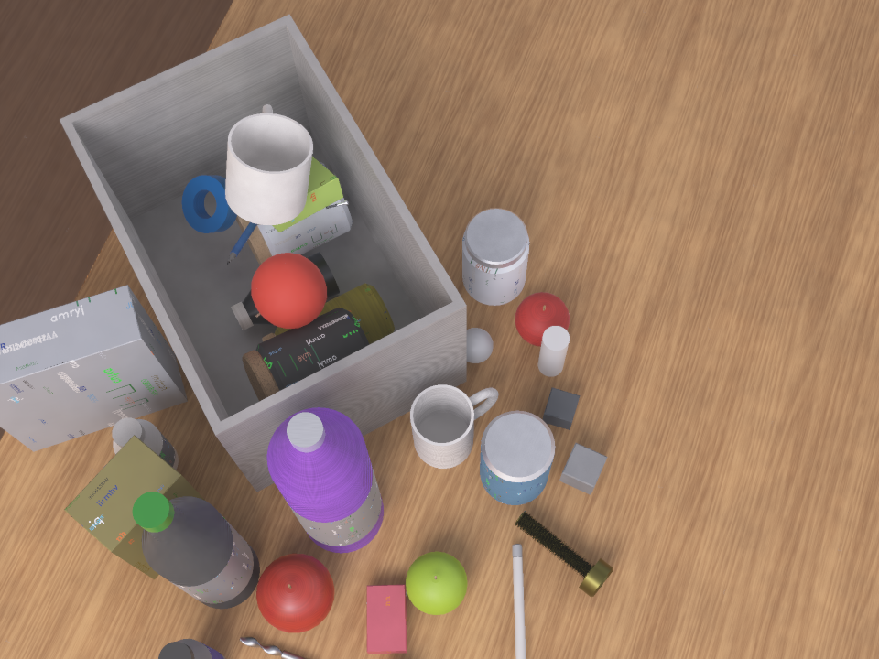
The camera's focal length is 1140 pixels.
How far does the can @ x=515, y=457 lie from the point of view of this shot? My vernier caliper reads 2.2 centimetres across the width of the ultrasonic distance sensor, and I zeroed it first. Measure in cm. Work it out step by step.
True size ~ 7.1 cm
Opposite edges: (481, 458), (552, 458)
Size in the image = 552 - 481 = 71 px
Distance from the camera = focal length * true size / size in the image = 1140 * 7.1 / 71 = 114.0 cm
